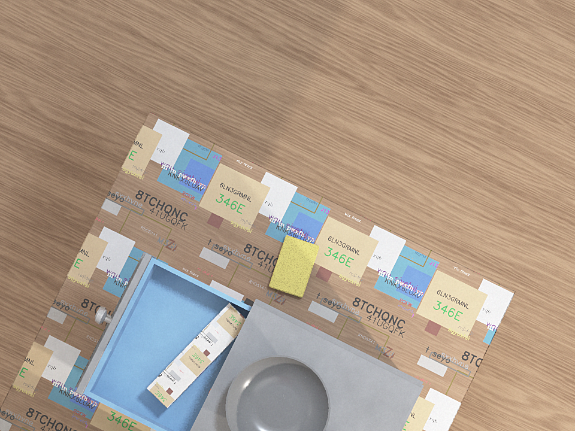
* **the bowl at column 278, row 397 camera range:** 9.3 ft
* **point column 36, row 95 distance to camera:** 13.3 ft
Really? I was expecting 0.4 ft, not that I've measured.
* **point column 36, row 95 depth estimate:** 13.3 ft
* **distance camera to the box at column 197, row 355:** 9.5 ft
